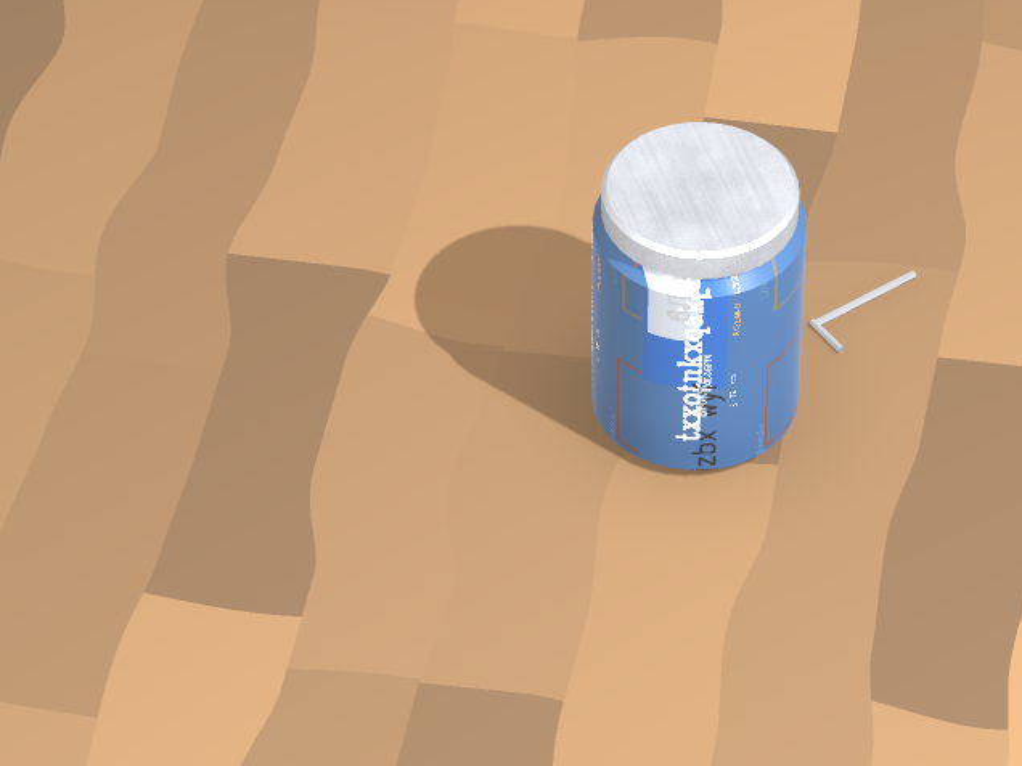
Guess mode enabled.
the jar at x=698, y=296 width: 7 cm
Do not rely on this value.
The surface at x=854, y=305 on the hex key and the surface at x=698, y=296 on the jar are 16 cm apart.
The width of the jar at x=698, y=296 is 8 cm.
